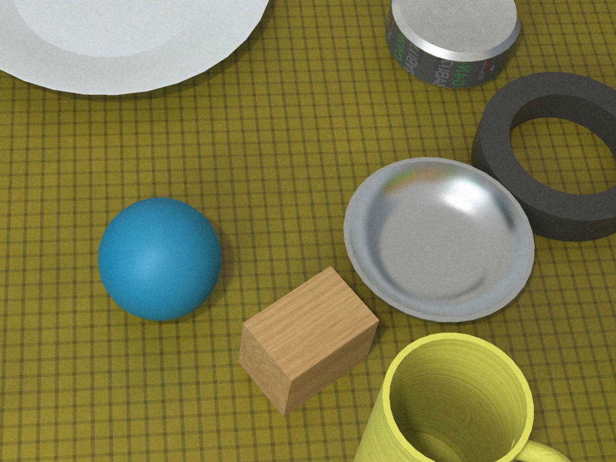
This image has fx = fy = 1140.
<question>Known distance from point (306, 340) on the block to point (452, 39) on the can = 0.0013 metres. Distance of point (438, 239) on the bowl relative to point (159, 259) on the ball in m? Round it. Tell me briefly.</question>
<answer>Straight line: 0.18 metres.</answer>
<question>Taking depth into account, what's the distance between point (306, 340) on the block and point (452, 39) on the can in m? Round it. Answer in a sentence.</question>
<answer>0.0013 metres can't be right. It looks like about 0.24 metres.</answer>
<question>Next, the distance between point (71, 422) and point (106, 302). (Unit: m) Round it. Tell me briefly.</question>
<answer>About 0.07 metres.</answer>
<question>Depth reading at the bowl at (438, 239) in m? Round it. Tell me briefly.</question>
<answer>About 0.68 metres from the camera.</answer>
